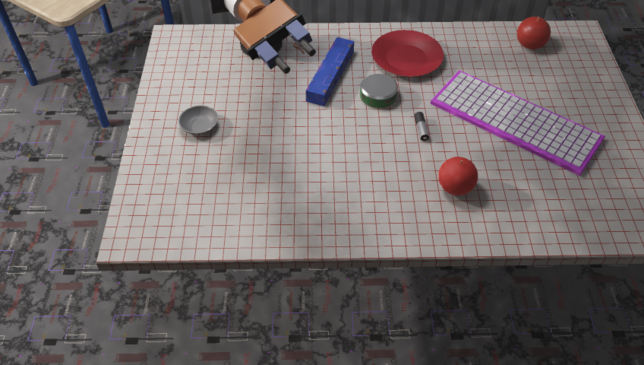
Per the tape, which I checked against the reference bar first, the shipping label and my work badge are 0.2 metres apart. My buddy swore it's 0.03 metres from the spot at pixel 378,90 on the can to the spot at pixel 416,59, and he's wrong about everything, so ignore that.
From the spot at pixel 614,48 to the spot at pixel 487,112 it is 1.41 metres.
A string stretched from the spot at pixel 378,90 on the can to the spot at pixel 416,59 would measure 0.18 metres.
